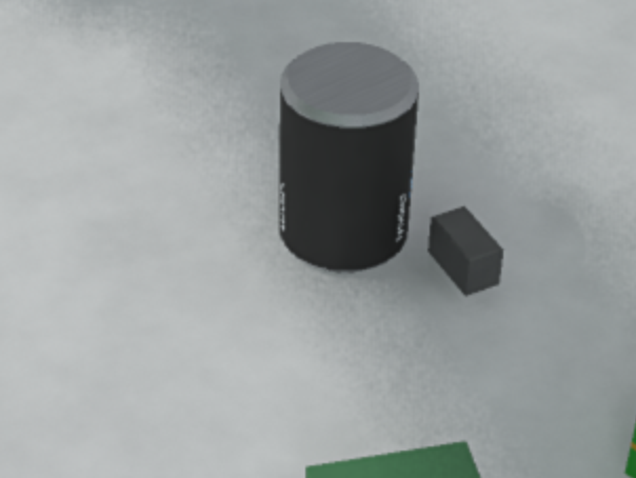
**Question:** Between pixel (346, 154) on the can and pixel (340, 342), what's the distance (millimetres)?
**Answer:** About 101 millimeters.

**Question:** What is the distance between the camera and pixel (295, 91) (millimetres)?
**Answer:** About 881 millimeters.

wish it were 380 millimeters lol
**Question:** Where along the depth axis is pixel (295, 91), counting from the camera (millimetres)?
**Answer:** About 881 millimeters.

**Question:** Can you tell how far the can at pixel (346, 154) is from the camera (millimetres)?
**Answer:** About 879 millimeters.

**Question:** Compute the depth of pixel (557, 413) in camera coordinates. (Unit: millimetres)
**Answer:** About 862 millimeters.

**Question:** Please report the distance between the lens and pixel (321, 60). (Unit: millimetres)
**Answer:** About 903 millimeters.

